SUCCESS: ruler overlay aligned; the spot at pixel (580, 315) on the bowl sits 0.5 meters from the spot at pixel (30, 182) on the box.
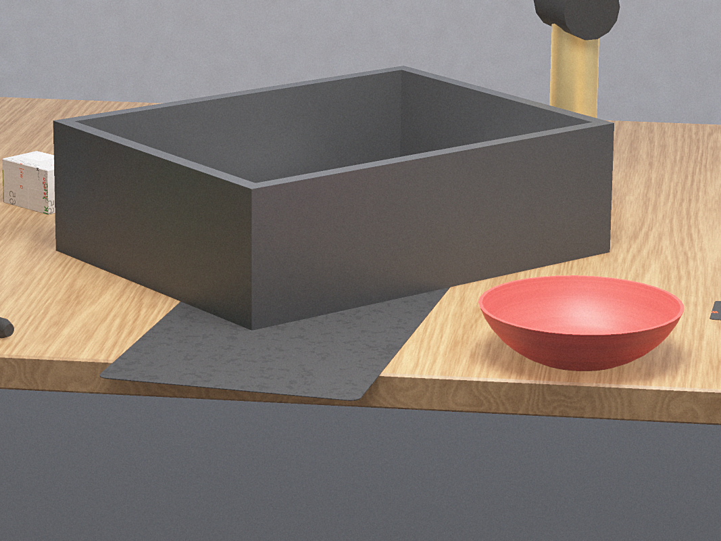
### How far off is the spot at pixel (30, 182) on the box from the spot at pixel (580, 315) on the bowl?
0.5 meters

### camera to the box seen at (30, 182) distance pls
2.2 meters

